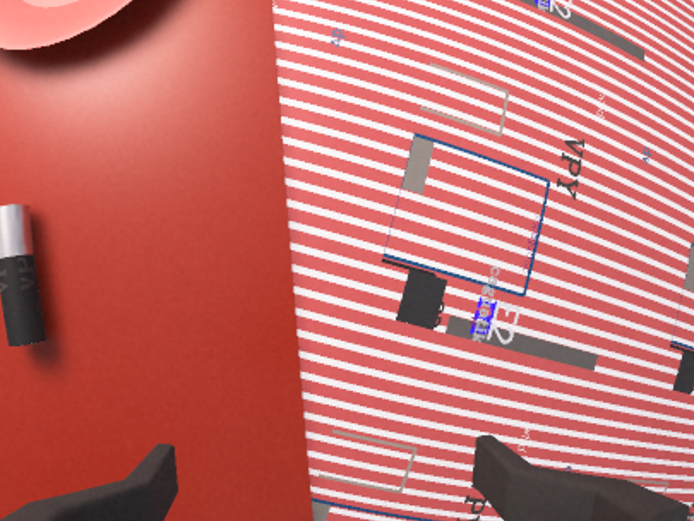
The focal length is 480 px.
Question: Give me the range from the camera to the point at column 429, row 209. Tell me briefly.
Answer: Its depth is about 235 mm.

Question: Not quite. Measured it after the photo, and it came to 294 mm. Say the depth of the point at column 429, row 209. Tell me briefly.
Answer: The stated value is 294 mm.

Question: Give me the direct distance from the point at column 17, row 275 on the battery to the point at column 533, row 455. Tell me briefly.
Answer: Straight line: 360 mm.

